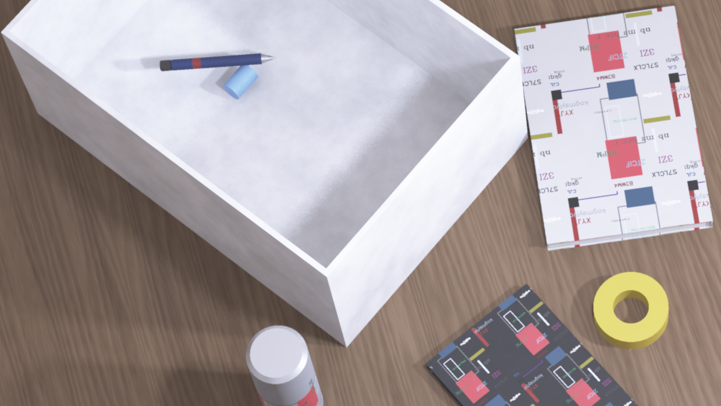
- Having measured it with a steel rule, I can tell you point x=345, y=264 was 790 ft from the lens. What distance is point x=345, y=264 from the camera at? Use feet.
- It looks closer to 8.3 ft, so I'd double-check that 790 ft.
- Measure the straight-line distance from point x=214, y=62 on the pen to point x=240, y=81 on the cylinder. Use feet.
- 0.1 ft.
